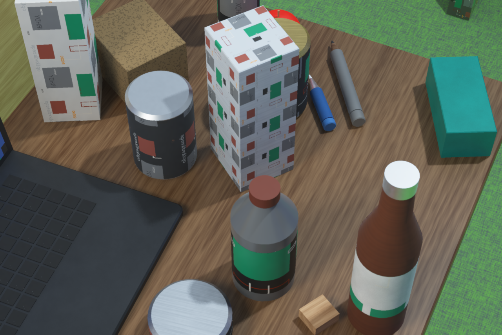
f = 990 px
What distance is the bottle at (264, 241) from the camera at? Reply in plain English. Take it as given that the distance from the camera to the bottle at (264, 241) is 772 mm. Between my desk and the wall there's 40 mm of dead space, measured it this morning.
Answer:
The scene depth at the bottle at (264, 241) is 772 mm.
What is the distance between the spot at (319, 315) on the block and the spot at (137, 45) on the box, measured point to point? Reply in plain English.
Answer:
The spot at (319, 315) on the block and the spot at (137, 45) on the box are 322 mm apart.
